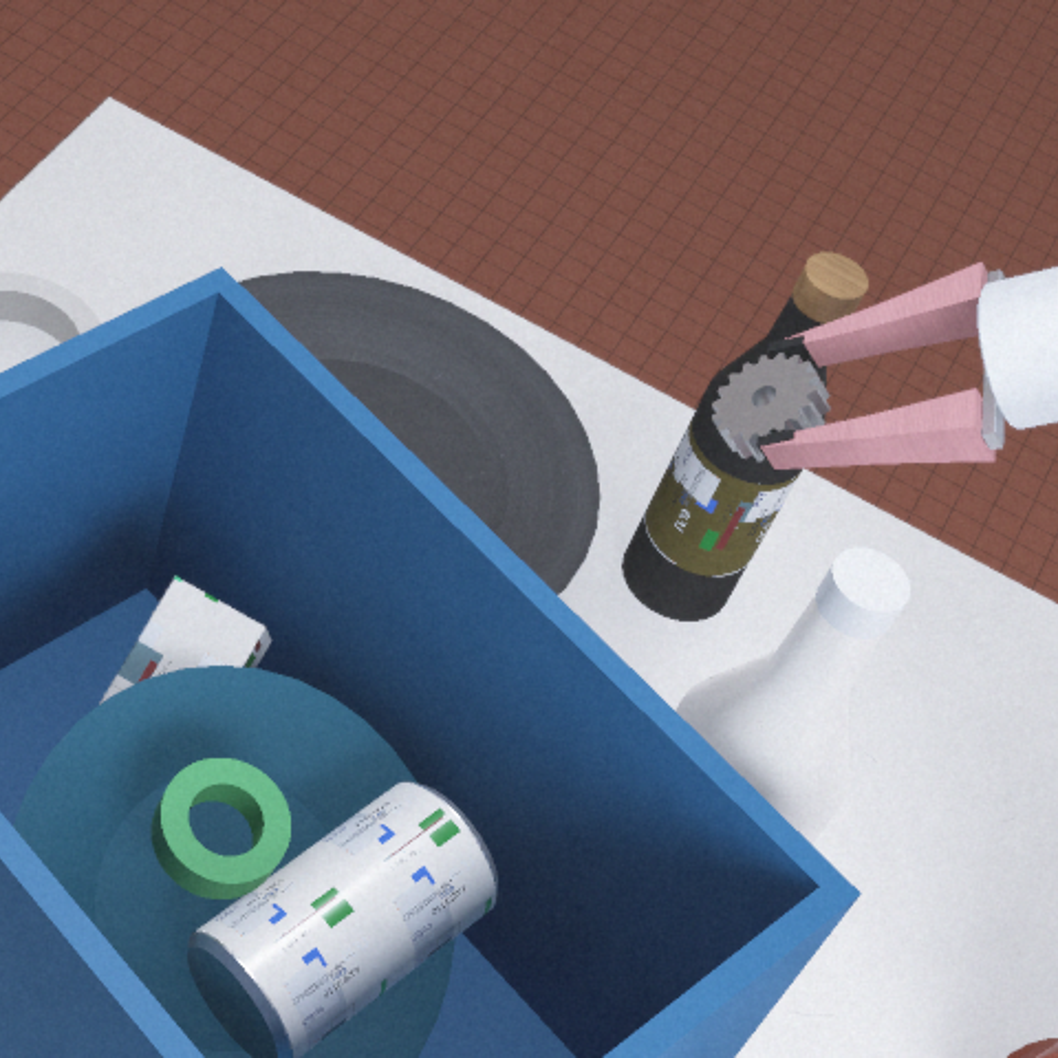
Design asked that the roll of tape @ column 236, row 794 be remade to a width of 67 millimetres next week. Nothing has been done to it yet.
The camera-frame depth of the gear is 1047 millimetres.
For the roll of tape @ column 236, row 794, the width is 54 millimetres.
